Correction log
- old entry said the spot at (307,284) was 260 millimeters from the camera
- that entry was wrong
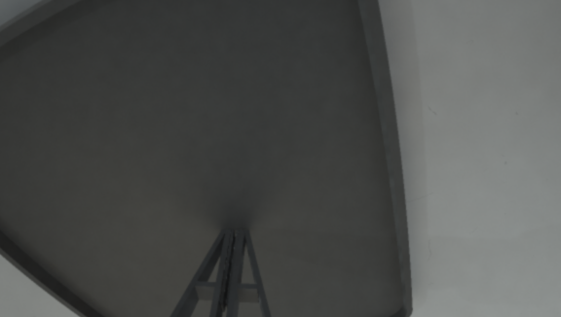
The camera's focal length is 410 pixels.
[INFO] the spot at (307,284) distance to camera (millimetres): 196
